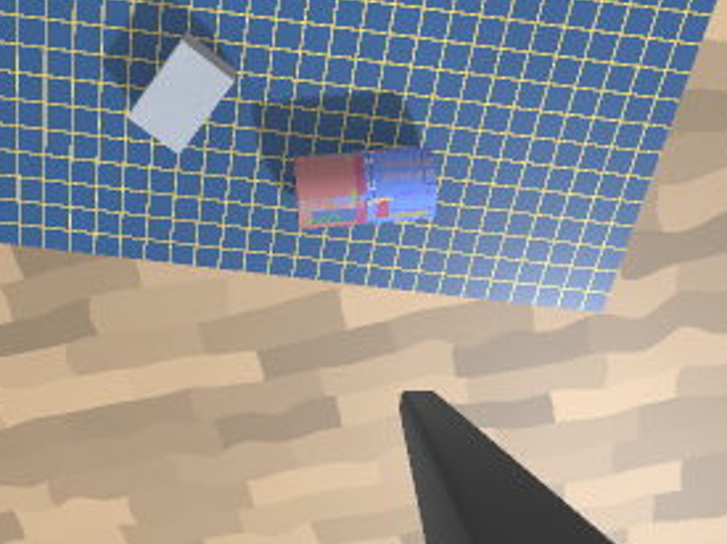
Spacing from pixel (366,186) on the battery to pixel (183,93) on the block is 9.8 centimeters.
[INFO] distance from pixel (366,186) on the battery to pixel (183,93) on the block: 9.8 centimeters.
